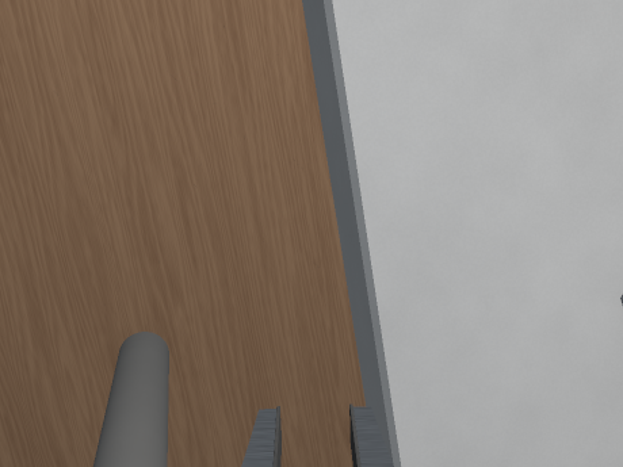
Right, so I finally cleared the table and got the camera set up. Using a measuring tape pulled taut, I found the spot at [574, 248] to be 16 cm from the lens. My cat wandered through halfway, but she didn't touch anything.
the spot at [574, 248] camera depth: 16 cm
